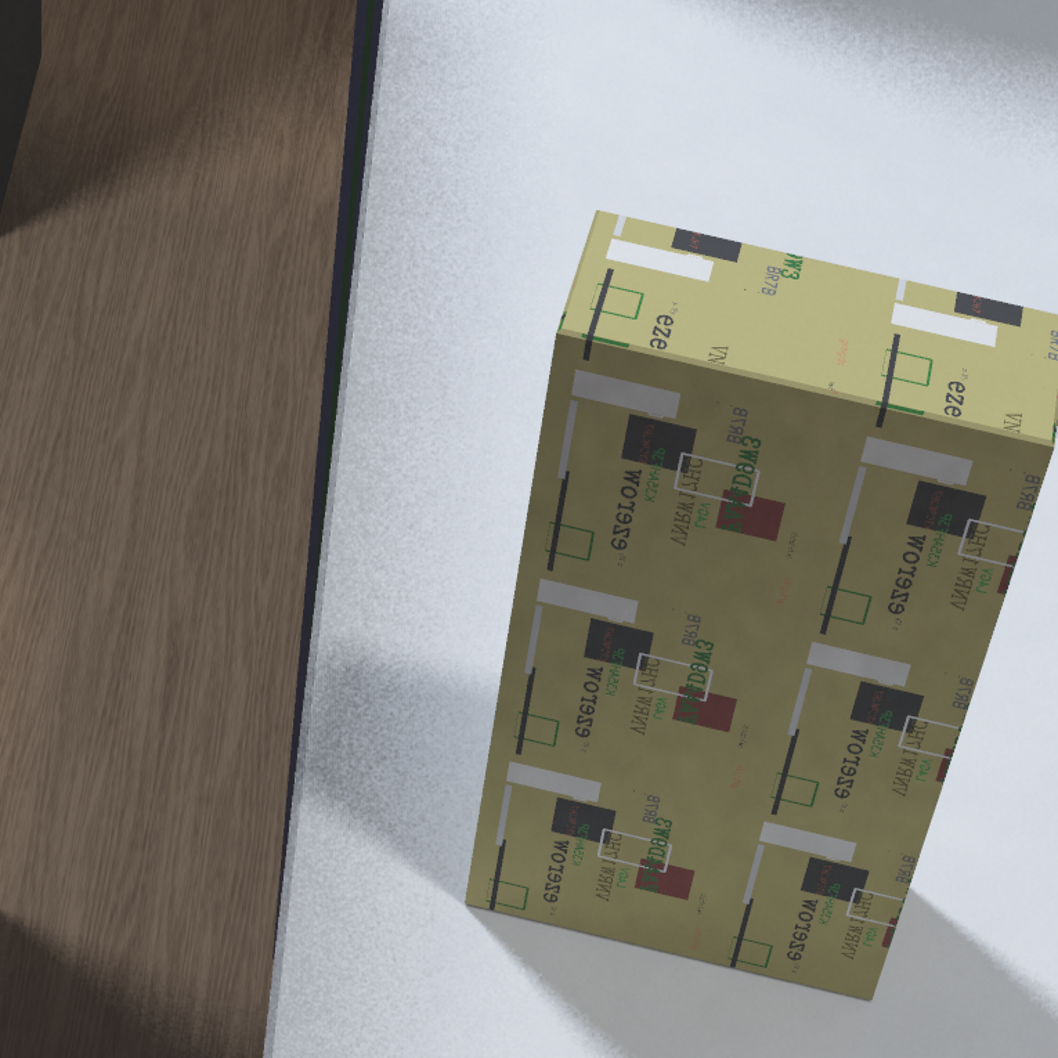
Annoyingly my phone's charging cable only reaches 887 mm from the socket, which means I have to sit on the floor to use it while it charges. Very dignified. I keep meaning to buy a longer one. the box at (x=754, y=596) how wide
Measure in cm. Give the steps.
Depth: about 57.2 cm
Endpoints: (520, 556), (982, 661)
Size in the image = sqrt((982 - 520)^2 + (661 - 556)^2) = 474 px
Focal length: about 2850 px
True size = depth * size in the image / focal length = 57.2 * 474 / 2850 = 9.5 cm
